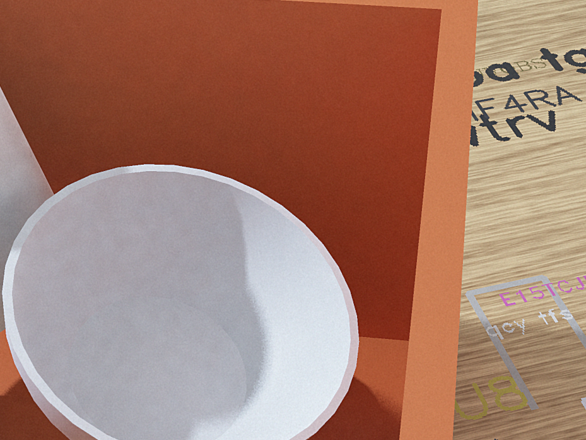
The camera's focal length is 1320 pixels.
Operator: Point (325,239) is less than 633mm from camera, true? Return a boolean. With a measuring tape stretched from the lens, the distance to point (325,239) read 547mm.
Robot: True.
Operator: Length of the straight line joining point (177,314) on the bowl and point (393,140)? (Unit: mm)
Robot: 108mm.
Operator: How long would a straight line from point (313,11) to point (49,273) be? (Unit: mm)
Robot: 133mm.
